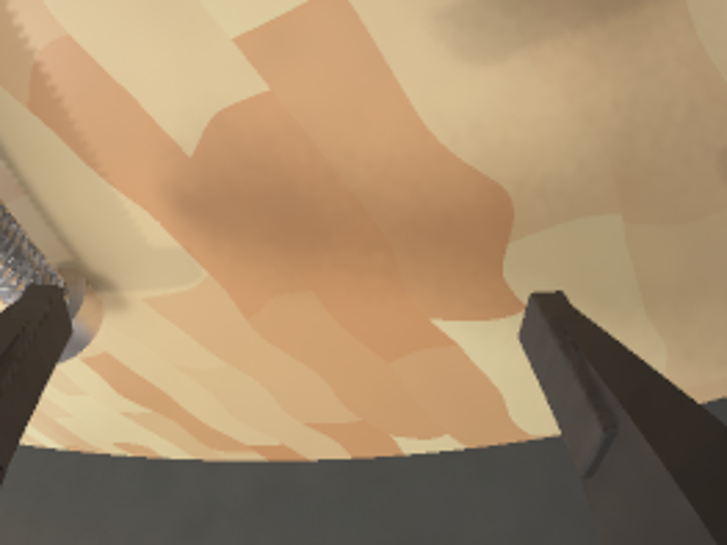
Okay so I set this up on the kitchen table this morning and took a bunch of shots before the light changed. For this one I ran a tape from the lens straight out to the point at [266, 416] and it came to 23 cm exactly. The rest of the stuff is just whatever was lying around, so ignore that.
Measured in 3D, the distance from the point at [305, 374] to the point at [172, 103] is 11.2 cm.
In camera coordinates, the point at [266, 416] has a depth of 23 cm.
